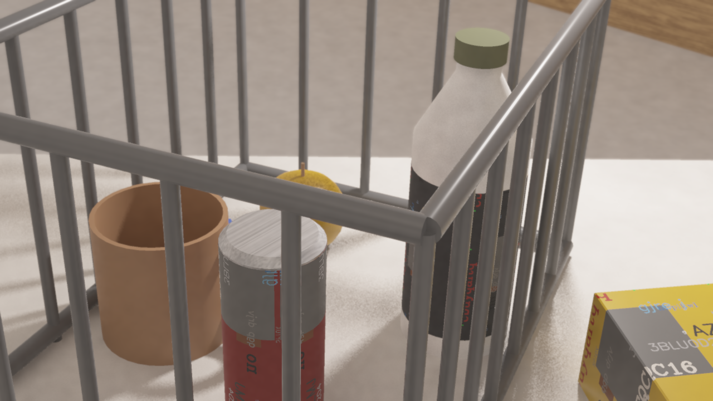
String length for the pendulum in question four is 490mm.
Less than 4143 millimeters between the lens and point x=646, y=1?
yes

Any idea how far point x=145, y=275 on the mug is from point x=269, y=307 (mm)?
125

